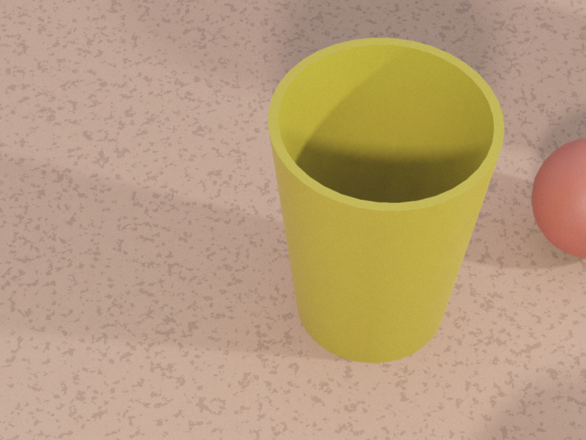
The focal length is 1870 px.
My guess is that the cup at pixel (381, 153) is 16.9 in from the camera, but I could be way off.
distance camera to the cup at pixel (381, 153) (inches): 23.5
